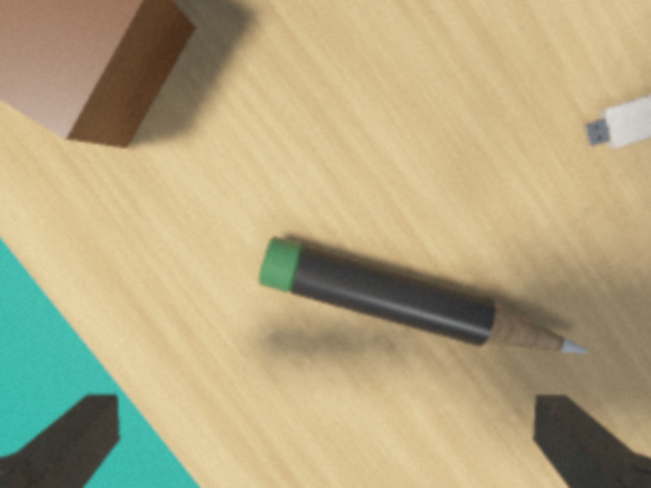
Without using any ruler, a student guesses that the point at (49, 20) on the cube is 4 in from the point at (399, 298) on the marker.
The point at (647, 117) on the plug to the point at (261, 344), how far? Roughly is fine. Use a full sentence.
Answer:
From the point at (647, 117) on the plug to the point at (261, 344) it is 6 in.
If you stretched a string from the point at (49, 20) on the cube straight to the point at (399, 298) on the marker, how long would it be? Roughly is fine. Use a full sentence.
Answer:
The direct distance between the point at (49, 20) on the cube and the point at (399, 298) on the marker works out to 5 in.
